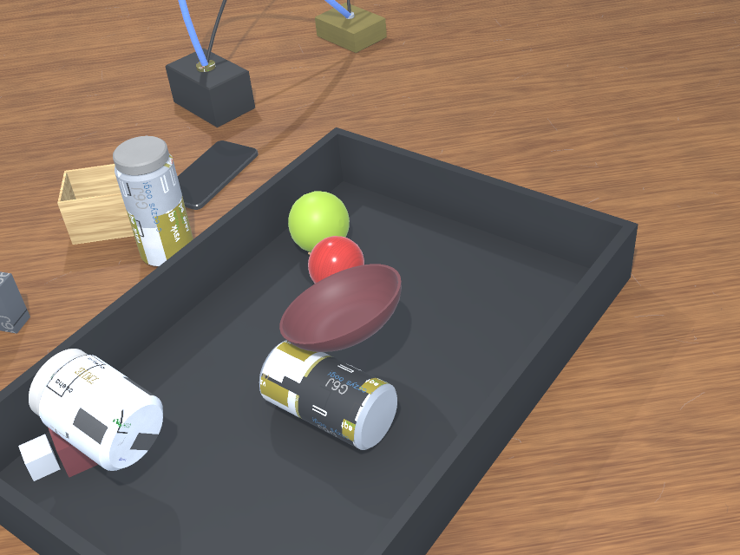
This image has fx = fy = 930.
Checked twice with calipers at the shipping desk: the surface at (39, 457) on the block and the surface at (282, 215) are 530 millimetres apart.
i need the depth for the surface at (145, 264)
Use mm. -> 1436
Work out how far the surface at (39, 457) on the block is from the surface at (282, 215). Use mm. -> 530
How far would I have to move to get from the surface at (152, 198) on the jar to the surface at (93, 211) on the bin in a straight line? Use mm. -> 169
